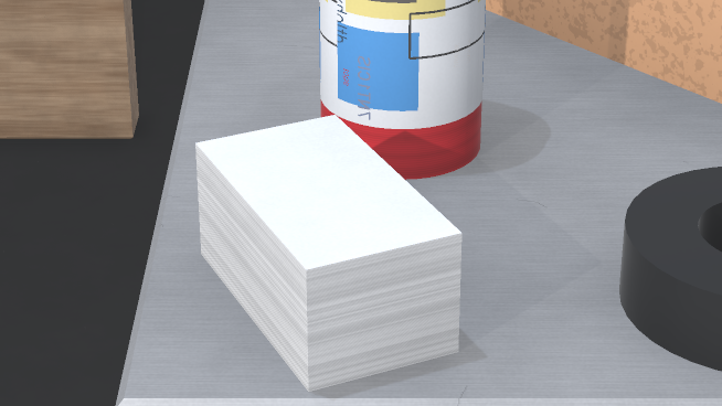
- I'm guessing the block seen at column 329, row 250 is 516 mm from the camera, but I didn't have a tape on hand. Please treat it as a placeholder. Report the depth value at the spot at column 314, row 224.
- ~373 mm
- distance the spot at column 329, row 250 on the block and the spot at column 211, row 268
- ~62 mm
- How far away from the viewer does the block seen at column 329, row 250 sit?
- ~363 mm
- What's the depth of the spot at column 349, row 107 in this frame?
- ~453 mm
